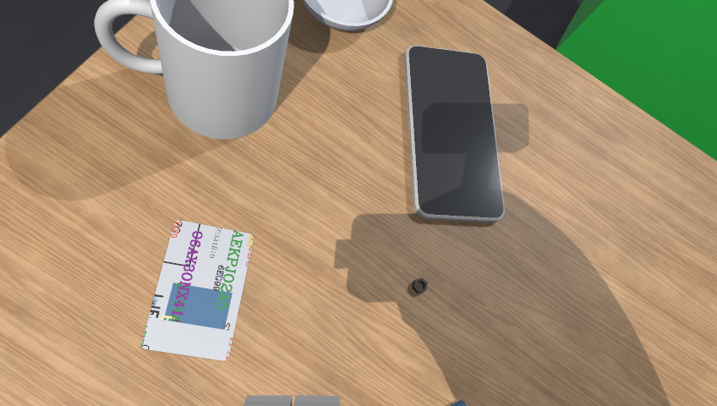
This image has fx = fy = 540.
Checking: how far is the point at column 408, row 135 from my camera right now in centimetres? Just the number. 43.1
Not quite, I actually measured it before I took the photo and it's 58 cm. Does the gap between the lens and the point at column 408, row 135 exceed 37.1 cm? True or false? True.
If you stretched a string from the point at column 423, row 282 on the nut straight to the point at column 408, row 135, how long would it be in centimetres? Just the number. 16.1
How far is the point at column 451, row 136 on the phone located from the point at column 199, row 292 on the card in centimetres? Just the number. 30.4
